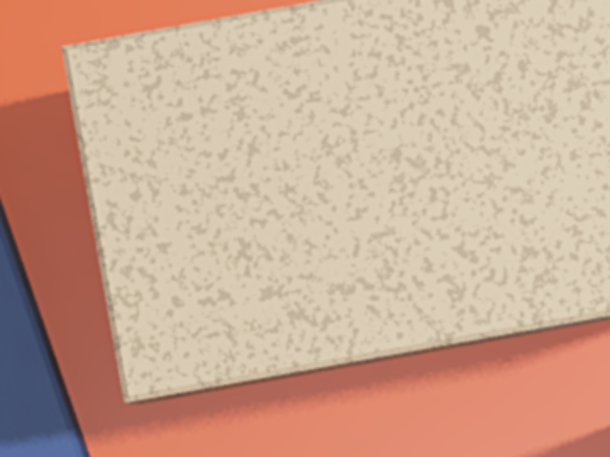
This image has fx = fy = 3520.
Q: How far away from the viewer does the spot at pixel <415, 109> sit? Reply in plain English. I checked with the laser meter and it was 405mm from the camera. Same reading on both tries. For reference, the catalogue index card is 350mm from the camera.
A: Based on your figure, 405mm.
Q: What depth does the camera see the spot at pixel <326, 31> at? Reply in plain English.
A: 405mm.
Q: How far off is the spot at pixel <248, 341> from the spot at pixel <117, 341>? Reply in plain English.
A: I get 15mm.
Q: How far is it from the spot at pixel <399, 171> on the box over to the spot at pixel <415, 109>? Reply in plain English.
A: It comes to 7mm.
